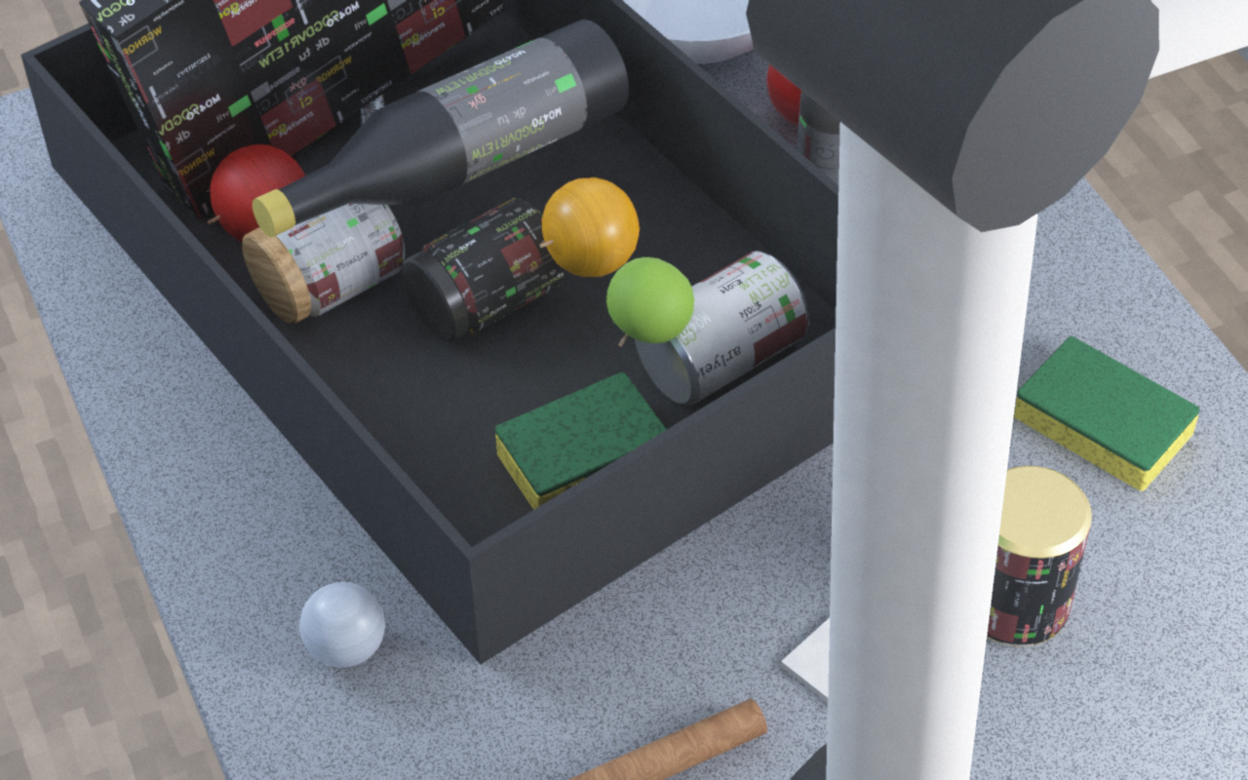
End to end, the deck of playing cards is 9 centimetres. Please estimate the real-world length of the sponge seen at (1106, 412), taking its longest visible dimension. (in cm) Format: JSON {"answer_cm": 11}
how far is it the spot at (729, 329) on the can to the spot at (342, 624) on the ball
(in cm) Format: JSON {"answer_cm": 35}
